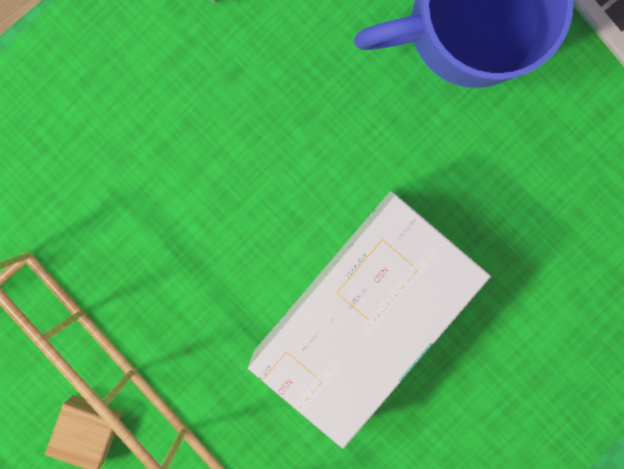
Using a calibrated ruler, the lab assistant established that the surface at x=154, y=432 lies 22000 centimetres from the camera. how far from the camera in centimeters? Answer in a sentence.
It looks closer to 87.5 centimetres, so I'd double-check that 22000 centimetres.
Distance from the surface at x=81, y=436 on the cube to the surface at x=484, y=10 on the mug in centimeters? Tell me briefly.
~34.6 centimetres
